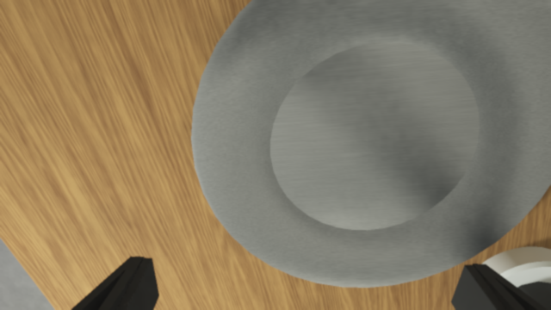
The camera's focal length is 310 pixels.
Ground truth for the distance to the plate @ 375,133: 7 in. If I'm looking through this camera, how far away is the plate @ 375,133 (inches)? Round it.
7

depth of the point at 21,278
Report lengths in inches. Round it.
47

